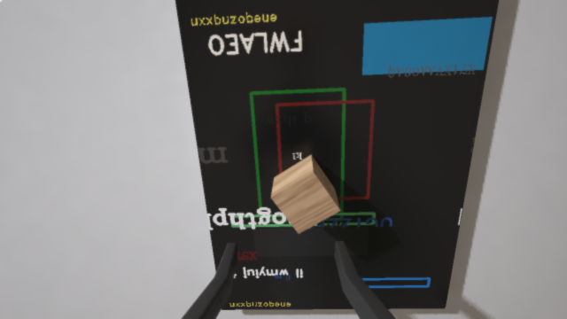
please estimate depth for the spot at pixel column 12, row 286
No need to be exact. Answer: around 24 centimeters
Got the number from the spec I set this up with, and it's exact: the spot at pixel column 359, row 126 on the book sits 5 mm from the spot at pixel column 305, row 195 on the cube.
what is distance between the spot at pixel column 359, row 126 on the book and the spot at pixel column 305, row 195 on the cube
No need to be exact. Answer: I think there's been a mix-up: it looks like 5 centimeters, not 5 mm.
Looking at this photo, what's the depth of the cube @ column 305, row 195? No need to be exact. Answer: around 17 centimeters
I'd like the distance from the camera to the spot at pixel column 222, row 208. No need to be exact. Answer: around 20 centimeters
